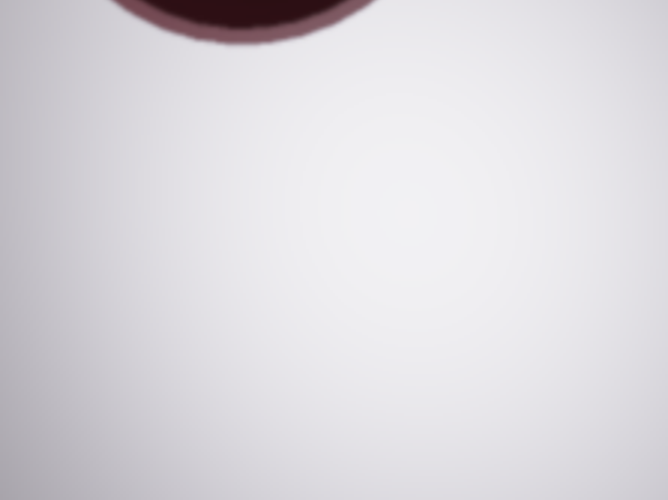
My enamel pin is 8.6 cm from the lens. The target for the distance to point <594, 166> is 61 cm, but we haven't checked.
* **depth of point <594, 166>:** 38 cm
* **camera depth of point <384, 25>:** 35 cm
